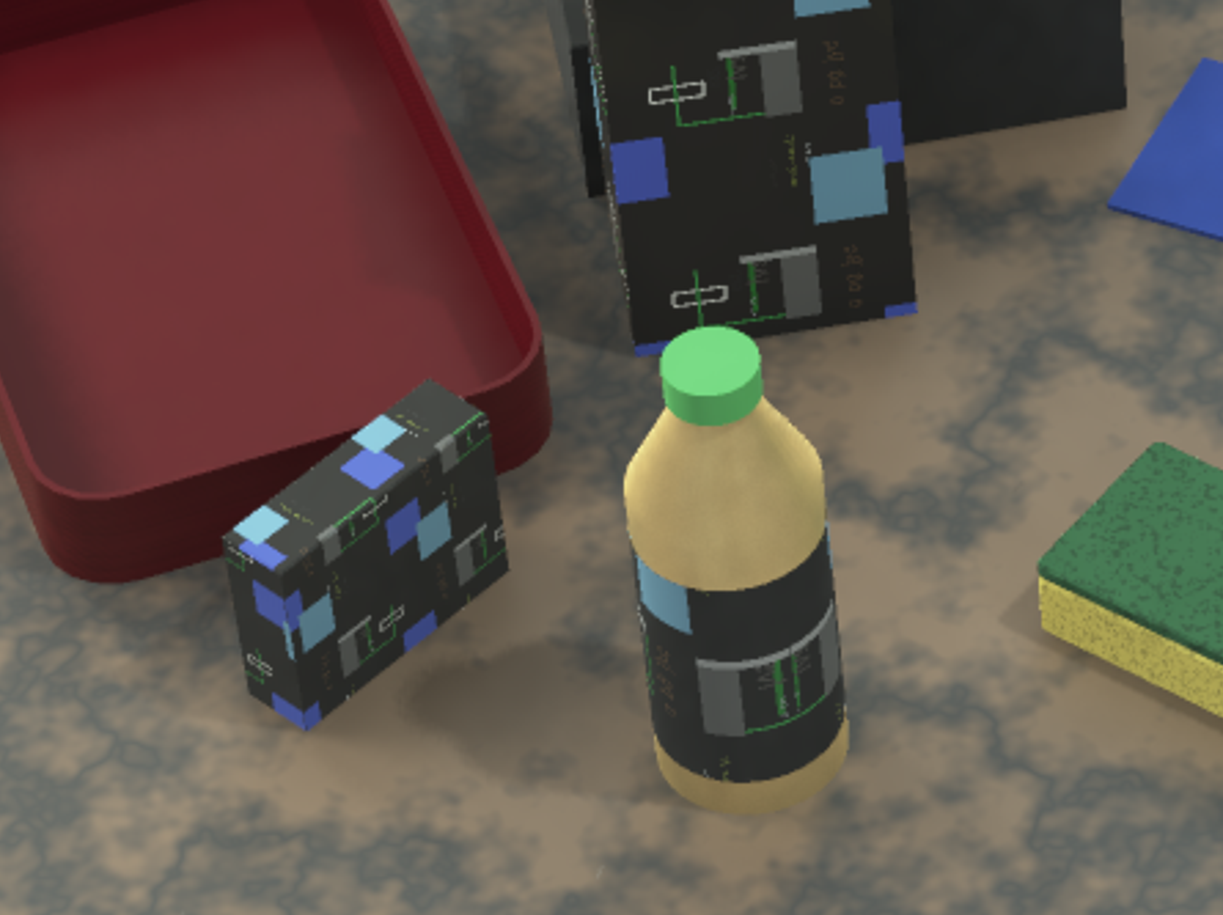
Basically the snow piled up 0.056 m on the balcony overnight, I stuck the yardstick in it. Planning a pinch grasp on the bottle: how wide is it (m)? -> 0.06
